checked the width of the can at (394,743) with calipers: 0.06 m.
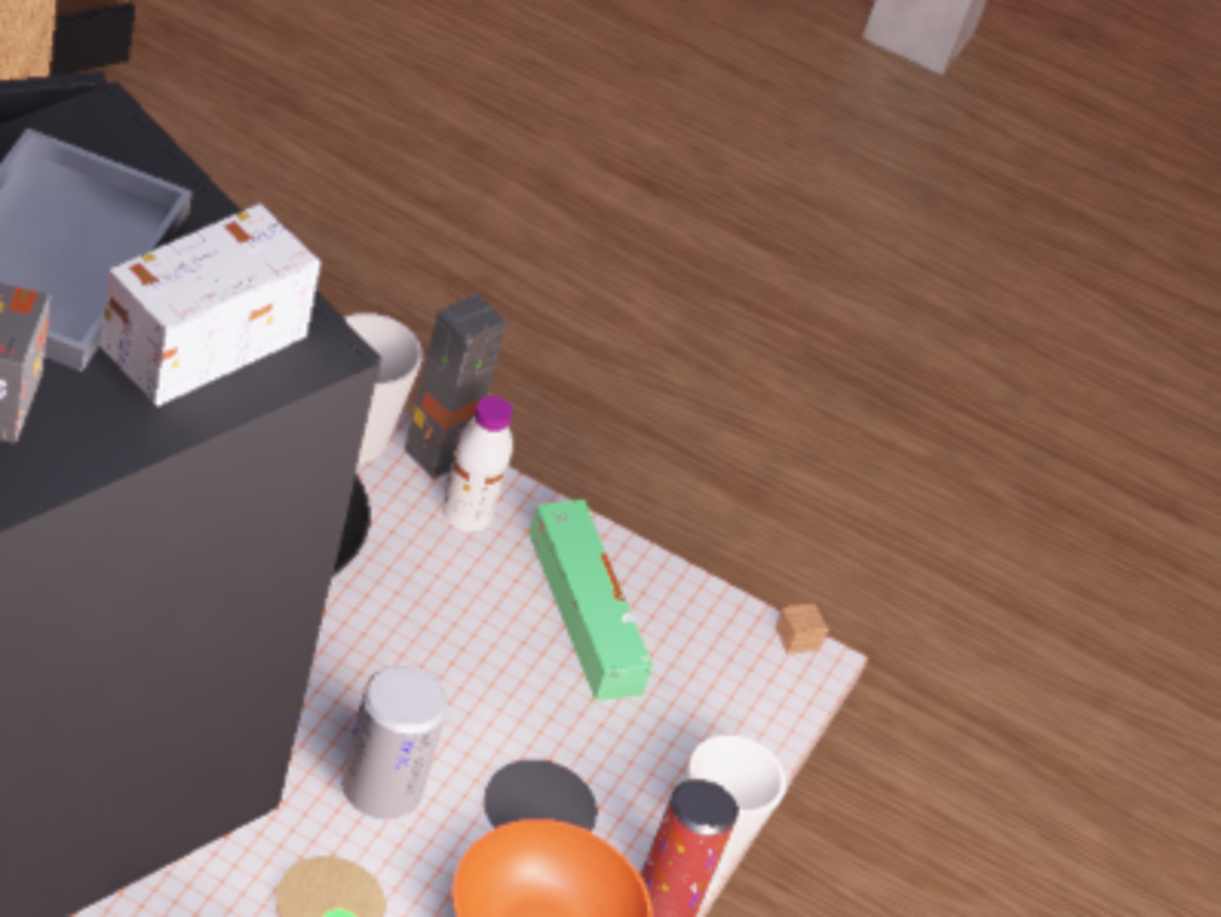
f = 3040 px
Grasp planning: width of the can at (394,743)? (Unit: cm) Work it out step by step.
Physical size = 6.0 cm (your figure)
So the width is 6.0 cm.
